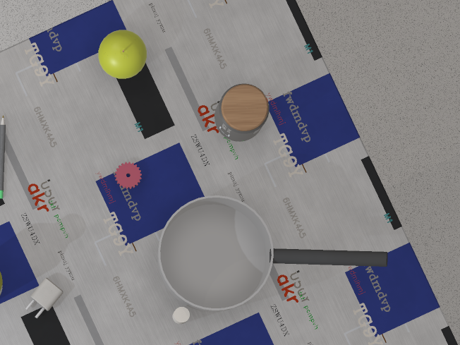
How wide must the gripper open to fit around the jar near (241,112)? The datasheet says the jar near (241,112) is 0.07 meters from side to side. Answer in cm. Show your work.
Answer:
Physical span ~ 7.0 cm (your figure)
There's nothing to calculate: the width is 7.0 cm.
